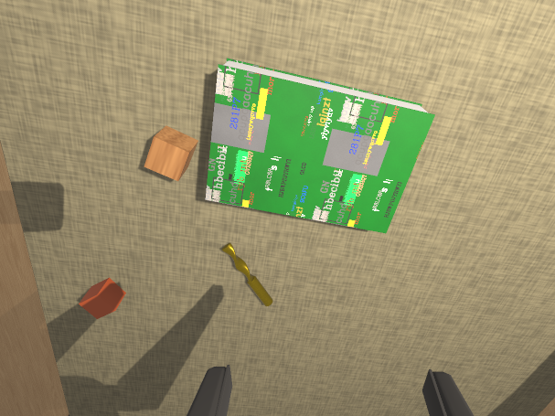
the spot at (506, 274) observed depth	0.389 meters
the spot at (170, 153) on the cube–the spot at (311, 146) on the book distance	0.12 meters
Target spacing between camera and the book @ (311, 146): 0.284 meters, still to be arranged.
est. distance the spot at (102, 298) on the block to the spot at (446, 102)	0.408 meters
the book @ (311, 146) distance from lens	0.288 meters
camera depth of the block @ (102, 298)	0.403 meters
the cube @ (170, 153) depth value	0.304 meters
